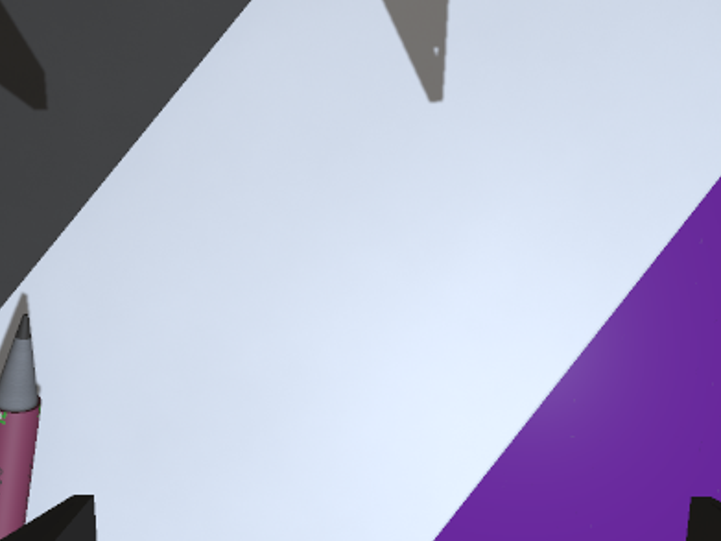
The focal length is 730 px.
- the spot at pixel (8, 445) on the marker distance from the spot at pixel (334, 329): 4 inches
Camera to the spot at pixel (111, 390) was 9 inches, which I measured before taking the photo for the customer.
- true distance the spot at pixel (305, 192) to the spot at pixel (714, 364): 39 inches
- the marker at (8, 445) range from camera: 9 inches
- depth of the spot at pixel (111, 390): 9 inches
